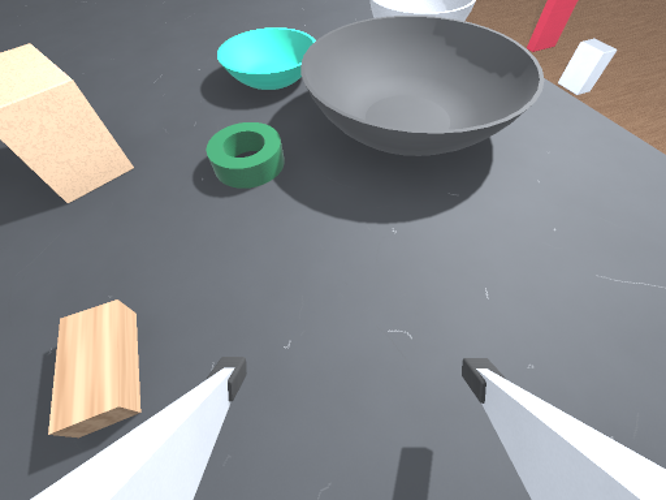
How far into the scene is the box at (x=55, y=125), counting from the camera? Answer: approximately 20.2 centimetres
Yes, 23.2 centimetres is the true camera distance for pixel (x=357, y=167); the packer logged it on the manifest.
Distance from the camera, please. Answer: 23.2 centimetres
